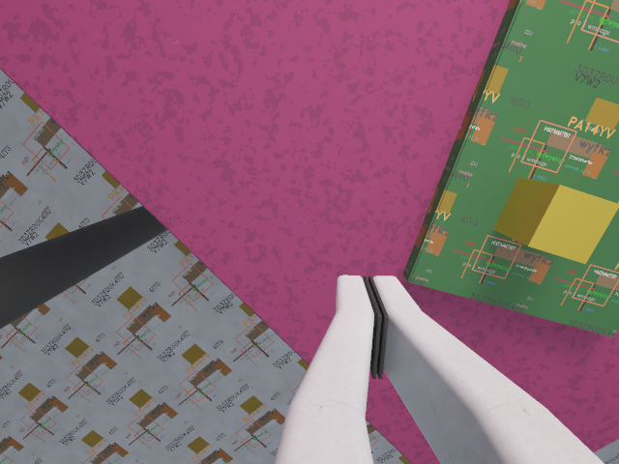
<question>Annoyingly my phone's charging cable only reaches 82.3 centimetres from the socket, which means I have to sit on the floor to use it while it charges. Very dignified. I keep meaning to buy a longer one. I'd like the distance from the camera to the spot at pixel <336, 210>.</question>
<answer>21.2 centimetres</answer>
